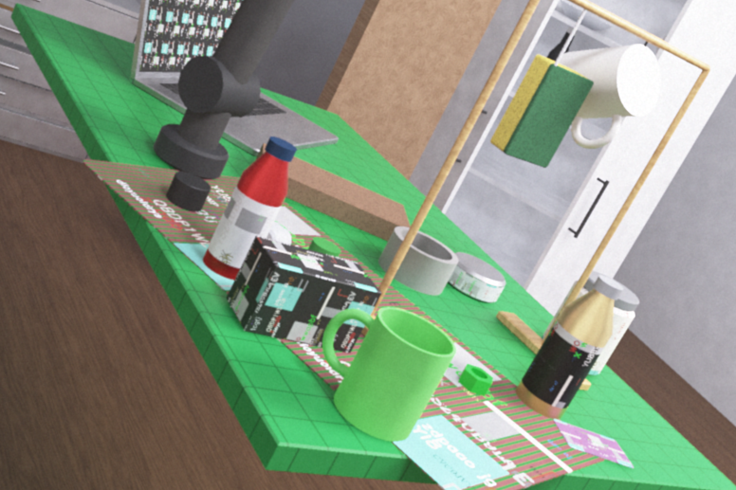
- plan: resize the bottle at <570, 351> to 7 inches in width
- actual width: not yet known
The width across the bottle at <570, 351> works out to 2.3 inches.
